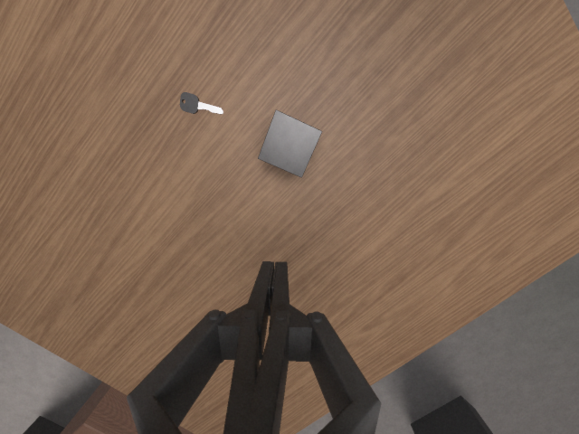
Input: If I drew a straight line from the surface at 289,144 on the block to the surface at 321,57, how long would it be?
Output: 10.3 centimetres
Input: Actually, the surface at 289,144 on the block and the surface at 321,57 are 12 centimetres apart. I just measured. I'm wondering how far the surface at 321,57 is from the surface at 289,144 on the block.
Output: 12 centimetres
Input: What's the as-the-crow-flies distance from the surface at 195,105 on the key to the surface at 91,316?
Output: 39.9 centimetres
